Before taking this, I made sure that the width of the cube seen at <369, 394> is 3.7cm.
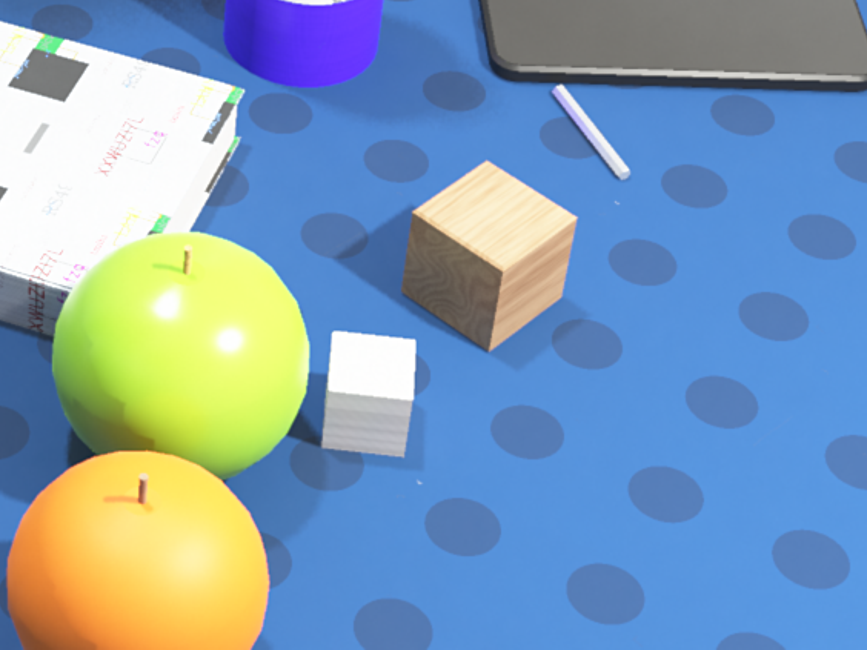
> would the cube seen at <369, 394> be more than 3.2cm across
yep
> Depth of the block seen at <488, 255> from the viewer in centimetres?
117.7cm
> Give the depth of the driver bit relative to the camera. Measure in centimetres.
132cm
